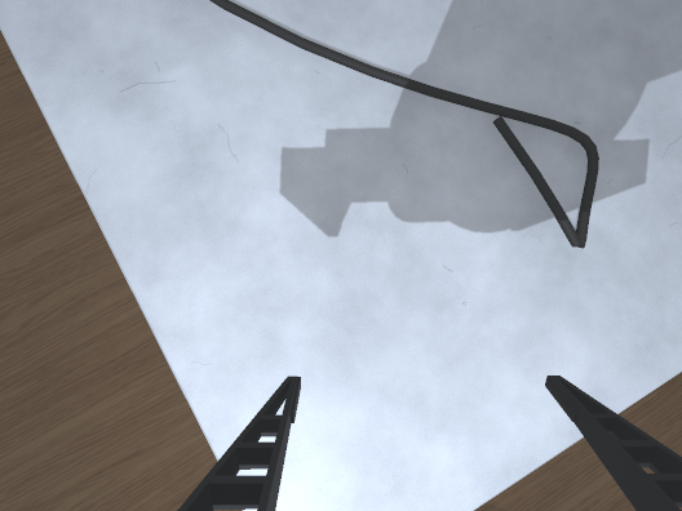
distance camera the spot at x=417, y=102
24.1 centimeters
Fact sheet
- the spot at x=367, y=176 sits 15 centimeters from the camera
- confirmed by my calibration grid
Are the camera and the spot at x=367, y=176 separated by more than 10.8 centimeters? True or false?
true
